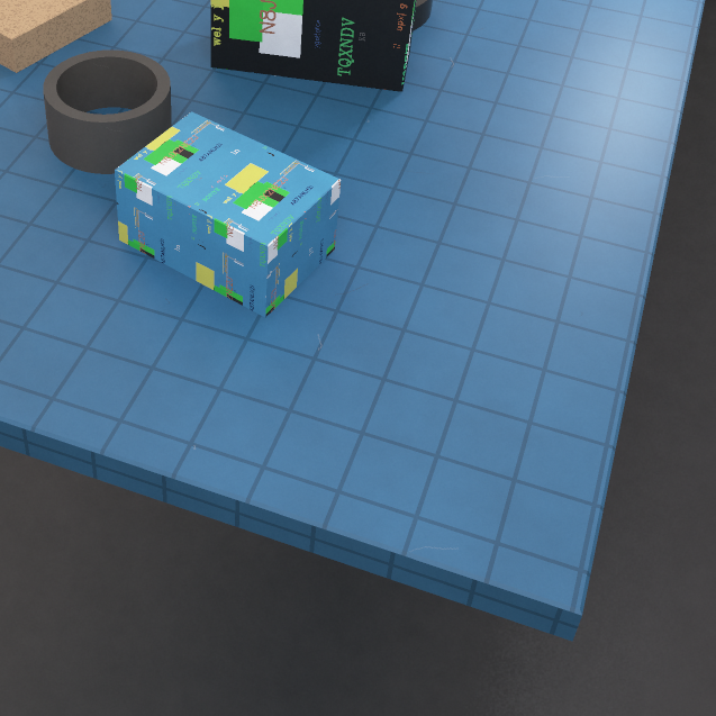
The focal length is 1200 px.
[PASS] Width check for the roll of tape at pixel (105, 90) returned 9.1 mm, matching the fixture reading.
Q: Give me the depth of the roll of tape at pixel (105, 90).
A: approx. 95.6 centimeters
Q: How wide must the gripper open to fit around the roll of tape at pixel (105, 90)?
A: It looks closer to 9.1 centimeters, so I'd double-check that 9.1 mm.
